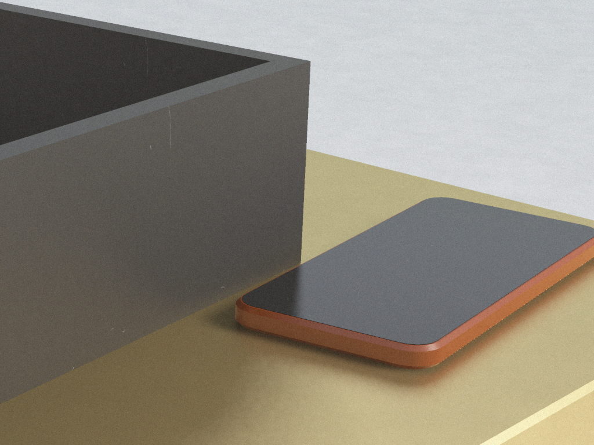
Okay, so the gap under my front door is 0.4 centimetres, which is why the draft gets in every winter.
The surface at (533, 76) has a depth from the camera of 430.6 centimetres.
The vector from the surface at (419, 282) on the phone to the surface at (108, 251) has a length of 12 centimetres.
